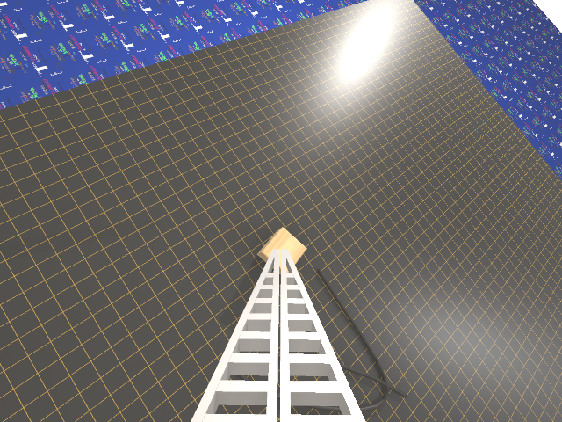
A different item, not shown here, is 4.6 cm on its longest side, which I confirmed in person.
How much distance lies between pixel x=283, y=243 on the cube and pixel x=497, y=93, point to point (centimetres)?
283.7

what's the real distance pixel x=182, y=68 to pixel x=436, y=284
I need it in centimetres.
40.2

